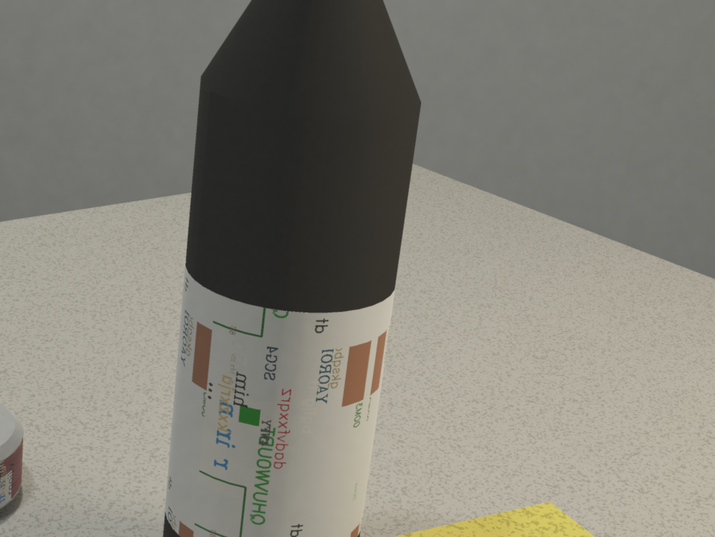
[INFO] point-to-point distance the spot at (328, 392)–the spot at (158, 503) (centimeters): 17.4
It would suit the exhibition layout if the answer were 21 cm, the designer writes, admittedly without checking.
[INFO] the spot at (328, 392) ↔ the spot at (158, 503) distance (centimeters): 17.4
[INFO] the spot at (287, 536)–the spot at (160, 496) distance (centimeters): 14.1
